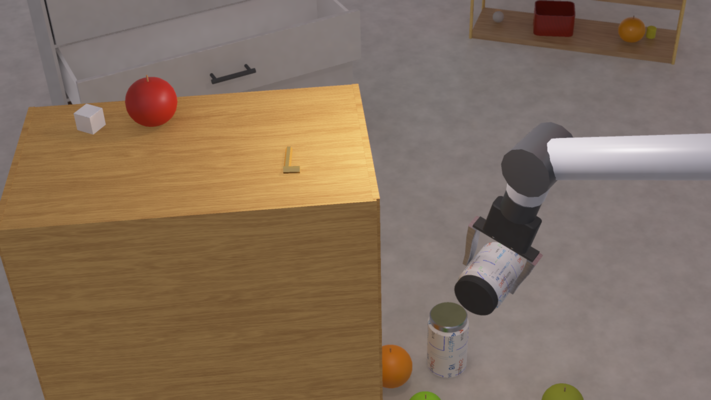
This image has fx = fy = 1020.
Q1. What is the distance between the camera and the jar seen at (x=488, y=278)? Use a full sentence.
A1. The camera sees the jar seen at (x=488, y=278) at a depth of 1.62 meters.

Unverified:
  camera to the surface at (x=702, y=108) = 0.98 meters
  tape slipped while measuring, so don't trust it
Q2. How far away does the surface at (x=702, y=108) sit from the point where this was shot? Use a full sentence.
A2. Measured from the camera, the surface at (x=702, y=108) is 2.72 meters away.

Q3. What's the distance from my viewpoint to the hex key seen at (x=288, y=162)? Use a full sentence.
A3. The depth of the hex key seen at (x=288, y=162) is 1.4 meters.

